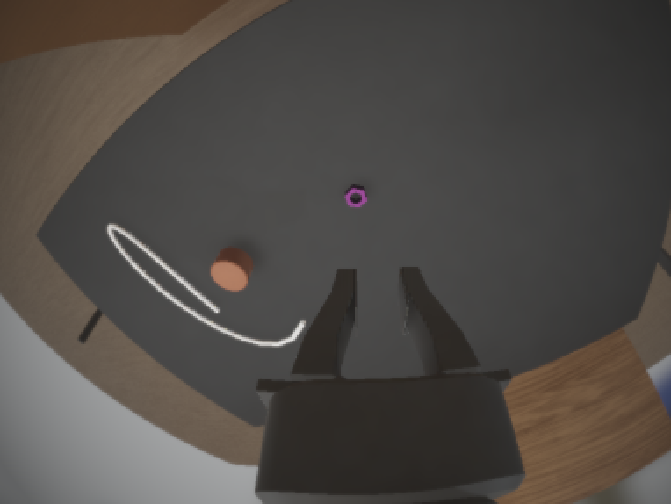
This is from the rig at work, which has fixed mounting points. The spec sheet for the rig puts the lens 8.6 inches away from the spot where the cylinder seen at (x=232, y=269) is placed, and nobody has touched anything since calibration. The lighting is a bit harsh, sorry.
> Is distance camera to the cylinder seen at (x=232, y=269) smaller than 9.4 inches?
yes
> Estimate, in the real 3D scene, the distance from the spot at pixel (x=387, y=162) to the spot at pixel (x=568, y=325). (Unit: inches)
11.7
